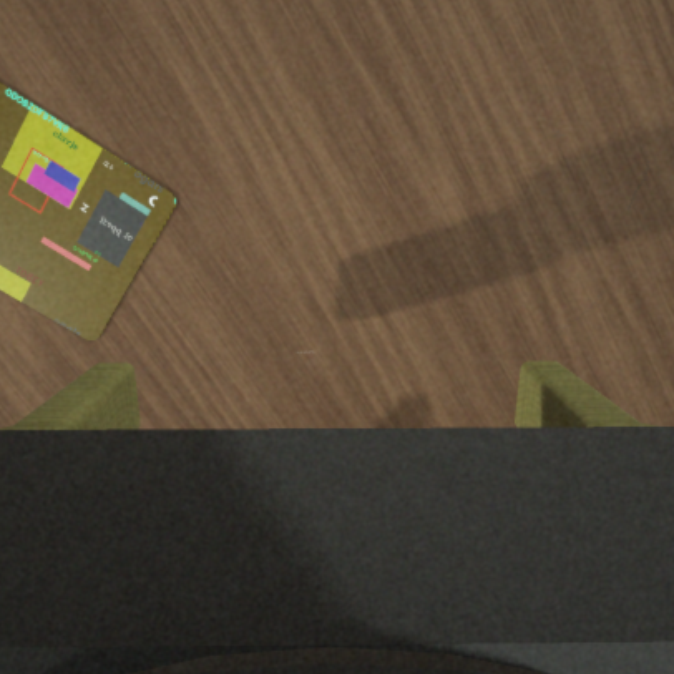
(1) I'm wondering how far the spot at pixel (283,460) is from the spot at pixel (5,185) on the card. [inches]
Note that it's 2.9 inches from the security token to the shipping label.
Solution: Approximately 5.5 inches.
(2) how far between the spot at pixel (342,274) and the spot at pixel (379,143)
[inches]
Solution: Approximately 1.6 inches.
